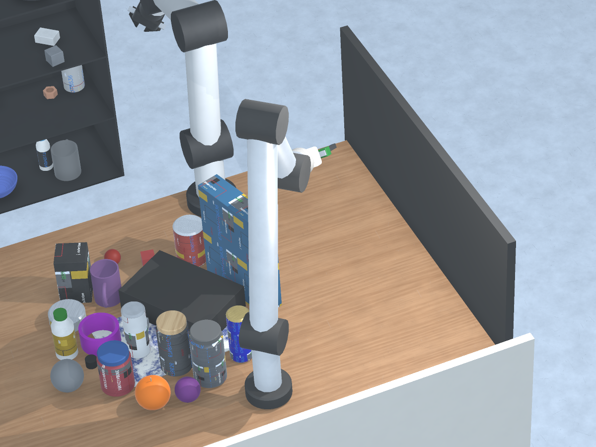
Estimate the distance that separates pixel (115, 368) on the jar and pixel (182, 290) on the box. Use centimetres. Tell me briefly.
About 30 cm, straight-line.

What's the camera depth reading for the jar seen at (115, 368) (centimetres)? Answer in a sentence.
It's about 434 cm away.

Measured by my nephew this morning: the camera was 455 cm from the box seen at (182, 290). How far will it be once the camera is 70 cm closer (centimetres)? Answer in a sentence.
Going by the figure you gave, it's 385 cm.

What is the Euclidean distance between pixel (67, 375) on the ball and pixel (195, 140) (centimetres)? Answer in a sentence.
It comes to 67 cm.

